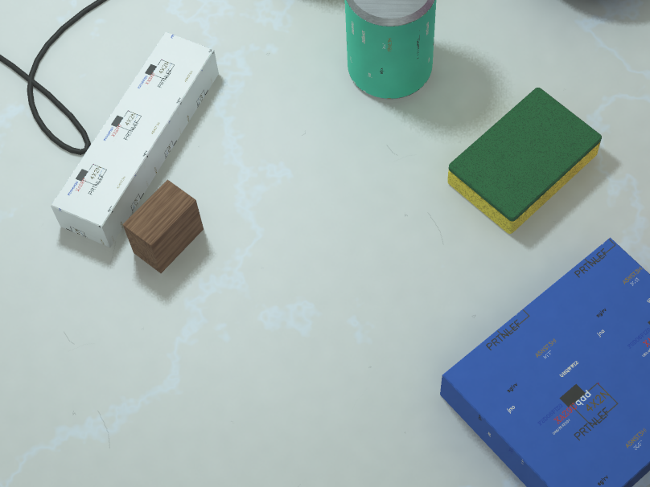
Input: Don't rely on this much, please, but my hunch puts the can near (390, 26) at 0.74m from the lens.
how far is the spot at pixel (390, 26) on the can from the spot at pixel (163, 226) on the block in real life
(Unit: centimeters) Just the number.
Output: 23.7
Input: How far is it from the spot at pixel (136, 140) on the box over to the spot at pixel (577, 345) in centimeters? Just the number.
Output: 39.1
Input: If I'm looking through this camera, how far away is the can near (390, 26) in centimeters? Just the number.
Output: 99.1
